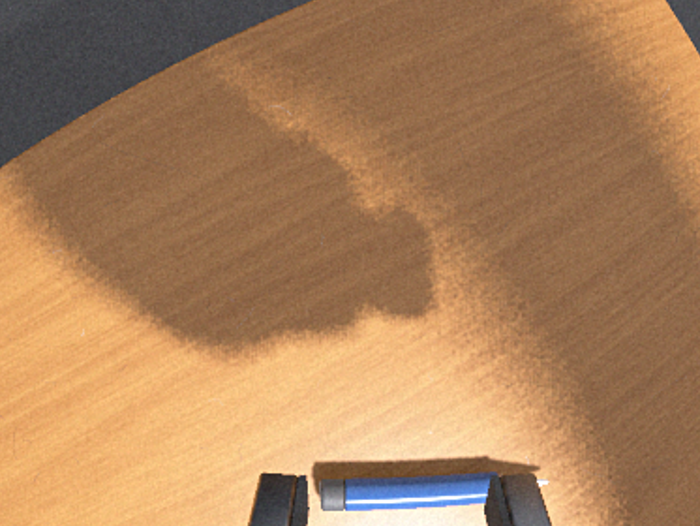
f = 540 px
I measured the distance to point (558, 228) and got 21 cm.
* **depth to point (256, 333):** 19.7 cm.
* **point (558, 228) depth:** 21 cm.
